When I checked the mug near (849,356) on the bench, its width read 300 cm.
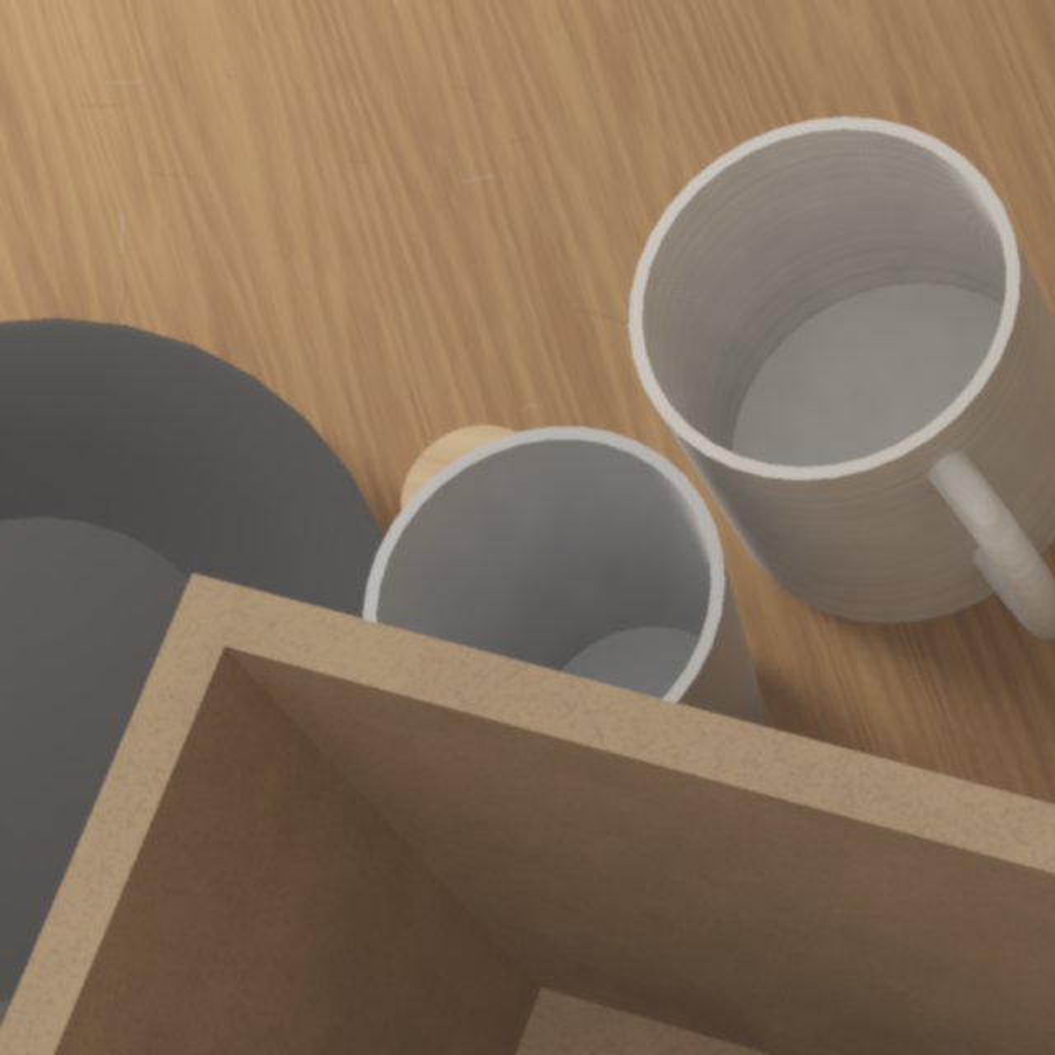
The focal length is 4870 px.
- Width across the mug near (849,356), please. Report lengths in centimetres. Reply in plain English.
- 300 cm can't be right. It looks like about 8.9 cm.
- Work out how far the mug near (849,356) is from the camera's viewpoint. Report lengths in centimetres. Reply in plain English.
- About 119.2 cm from the camera.
